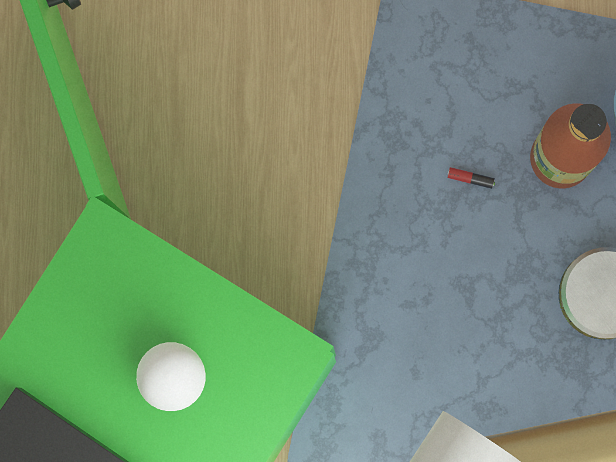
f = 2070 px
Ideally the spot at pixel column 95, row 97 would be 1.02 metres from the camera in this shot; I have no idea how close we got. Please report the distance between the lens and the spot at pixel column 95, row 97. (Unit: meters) 1.98 metres
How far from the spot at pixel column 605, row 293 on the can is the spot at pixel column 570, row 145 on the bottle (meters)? 0.19 metres
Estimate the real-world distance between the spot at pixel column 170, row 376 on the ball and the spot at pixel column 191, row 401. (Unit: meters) 0.03 metres
